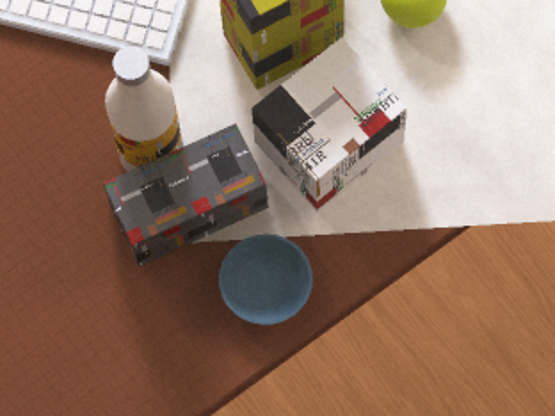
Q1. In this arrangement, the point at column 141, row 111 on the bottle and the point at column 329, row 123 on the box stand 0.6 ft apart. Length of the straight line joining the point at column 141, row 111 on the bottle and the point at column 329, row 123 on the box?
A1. Based on your figure, 0.6 ft.

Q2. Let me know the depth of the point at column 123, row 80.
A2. Depth: 6.8 ft.

